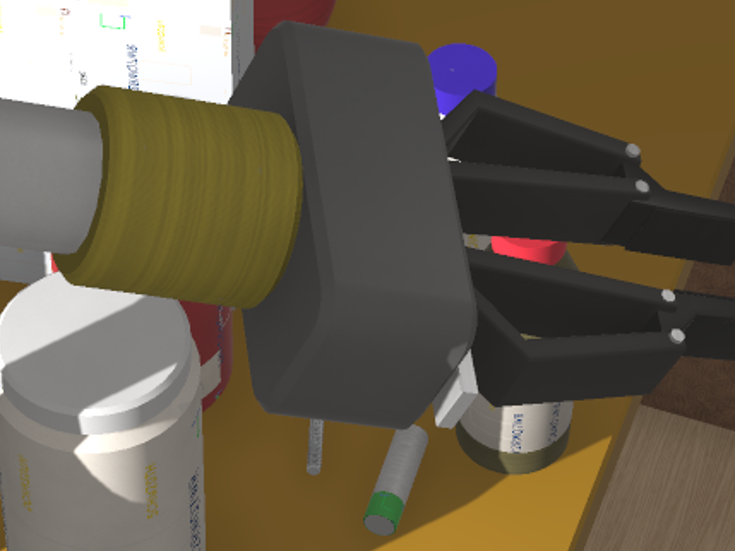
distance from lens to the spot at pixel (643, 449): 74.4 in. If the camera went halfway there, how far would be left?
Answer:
37.2 in
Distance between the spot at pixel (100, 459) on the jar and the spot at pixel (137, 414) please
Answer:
0.7 in
